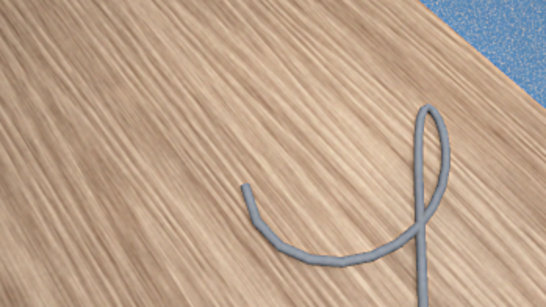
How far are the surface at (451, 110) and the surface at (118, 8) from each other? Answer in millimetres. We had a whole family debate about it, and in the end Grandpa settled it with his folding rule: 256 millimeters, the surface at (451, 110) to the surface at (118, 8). 256 millimeters
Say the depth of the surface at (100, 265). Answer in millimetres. 306 millimeters
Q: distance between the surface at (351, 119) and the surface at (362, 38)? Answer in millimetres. 73 millimeters
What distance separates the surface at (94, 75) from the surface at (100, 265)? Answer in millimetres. 136 millimeters
